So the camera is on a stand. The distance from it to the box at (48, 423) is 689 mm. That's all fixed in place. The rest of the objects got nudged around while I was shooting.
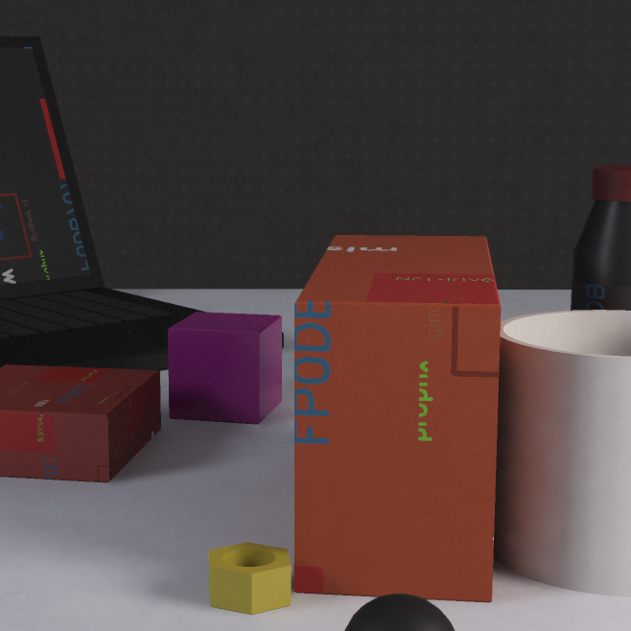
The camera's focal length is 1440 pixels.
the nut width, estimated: 30 mm.
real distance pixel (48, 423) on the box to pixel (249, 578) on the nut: 194 mm.
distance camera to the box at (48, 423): 689 mm.
